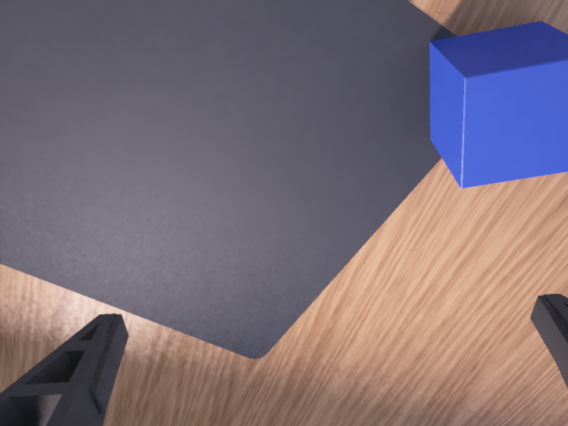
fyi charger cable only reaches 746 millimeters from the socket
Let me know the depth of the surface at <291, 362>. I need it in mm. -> about 384 millimeters
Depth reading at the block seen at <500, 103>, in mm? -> about 206 millimeters
